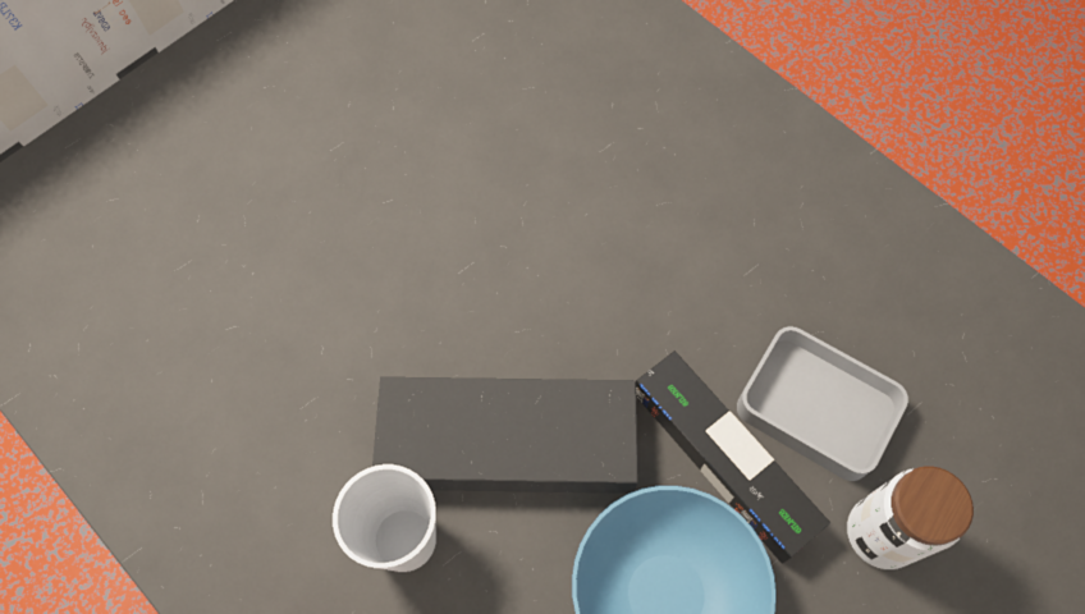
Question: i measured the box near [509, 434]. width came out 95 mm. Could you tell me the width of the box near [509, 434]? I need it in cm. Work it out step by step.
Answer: True size ≈ 9.5 cm, as given
So the width is 9.5 cm.
